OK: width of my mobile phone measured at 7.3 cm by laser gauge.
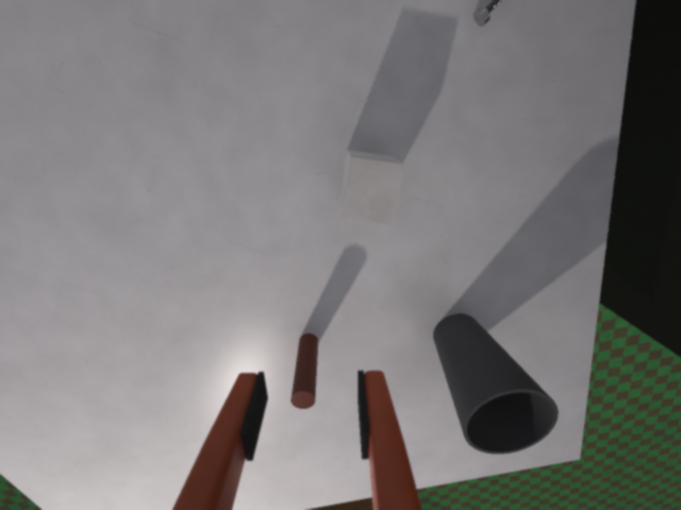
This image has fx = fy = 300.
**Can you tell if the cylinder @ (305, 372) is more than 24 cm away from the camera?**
yes

